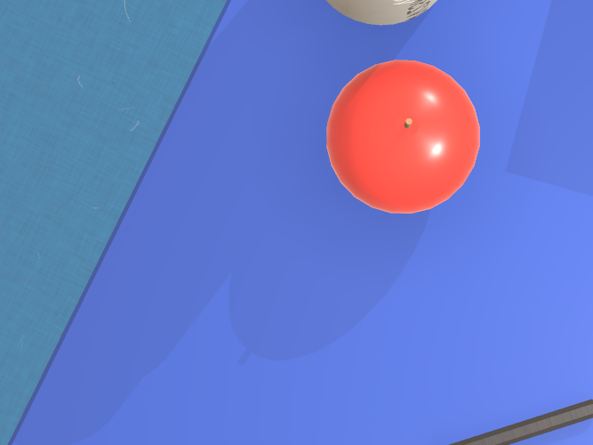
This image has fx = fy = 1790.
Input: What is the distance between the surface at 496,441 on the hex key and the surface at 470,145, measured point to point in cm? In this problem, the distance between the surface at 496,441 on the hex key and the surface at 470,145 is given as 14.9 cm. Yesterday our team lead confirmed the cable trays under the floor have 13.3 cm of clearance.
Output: 14.9
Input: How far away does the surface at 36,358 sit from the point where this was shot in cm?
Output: 183.1
